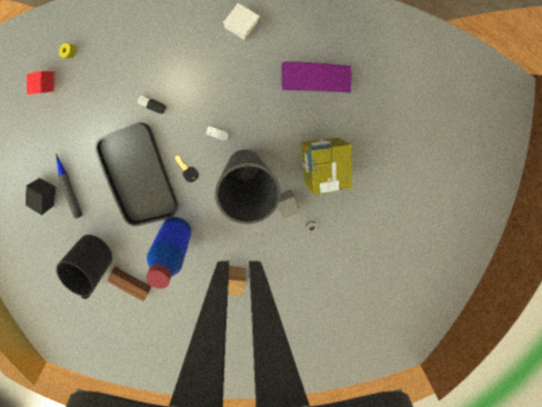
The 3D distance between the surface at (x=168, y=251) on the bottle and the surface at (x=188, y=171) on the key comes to 11.8 centimetres.
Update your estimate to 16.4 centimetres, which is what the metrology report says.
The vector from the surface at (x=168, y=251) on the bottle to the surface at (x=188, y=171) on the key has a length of 16.4 centimetres.
